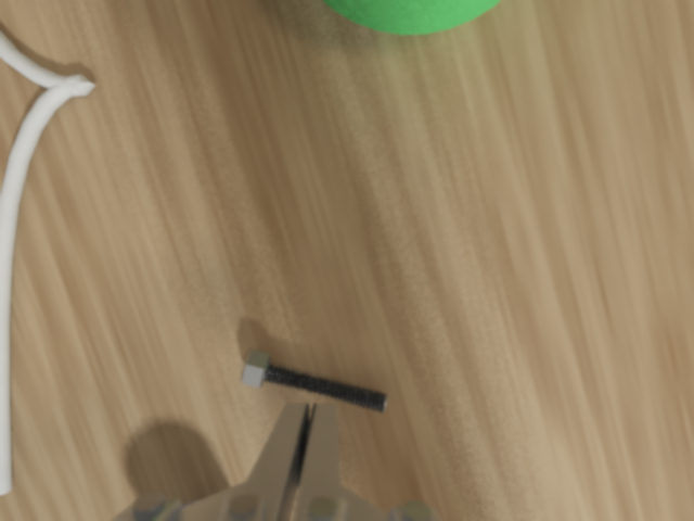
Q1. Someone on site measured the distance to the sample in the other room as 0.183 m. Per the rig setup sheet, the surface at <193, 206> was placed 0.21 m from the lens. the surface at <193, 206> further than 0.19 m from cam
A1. Yes.

